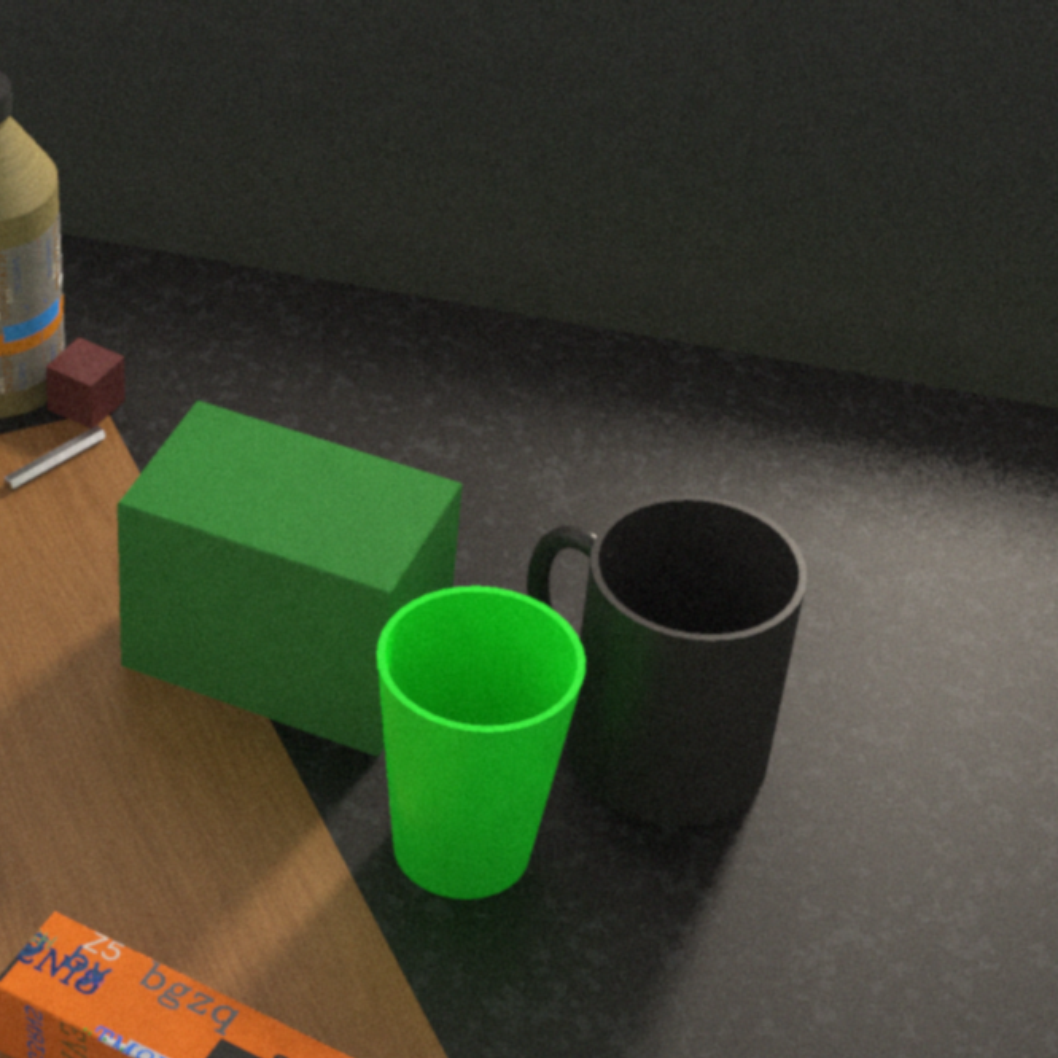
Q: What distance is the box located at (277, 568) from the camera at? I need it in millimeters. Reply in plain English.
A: The box located at (277, 568) sits 1209 mm from the camera.
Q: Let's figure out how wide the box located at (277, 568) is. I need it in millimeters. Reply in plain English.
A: In reality, the box located at (277, 568) is 130 mm wide.
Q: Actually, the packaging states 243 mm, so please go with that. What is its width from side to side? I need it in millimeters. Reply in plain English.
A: Width-wise, the box located at (277, 568) comes in at 243 mm.
